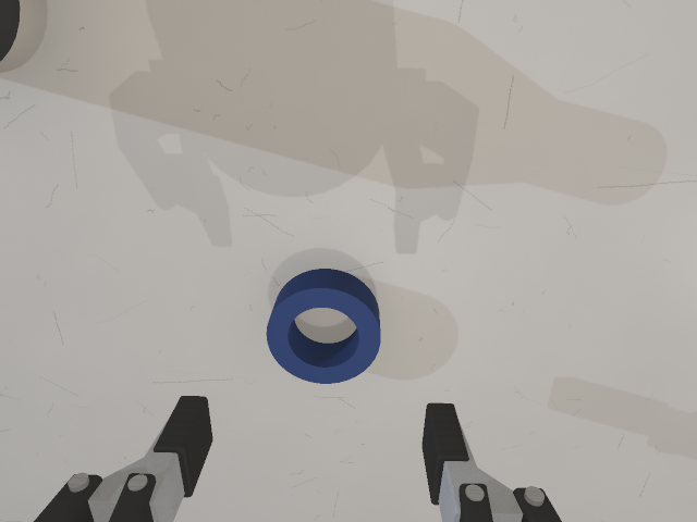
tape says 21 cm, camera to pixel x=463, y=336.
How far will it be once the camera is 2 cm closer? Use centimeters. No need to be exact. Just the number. 19
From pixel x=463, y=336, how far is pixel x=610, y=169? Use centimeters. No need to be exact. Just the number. 9
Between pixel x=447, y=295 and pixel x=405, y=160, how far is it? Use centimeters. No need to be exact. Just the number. 6
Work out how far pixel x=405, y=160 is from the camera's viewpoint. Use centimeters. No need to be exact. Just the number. 18
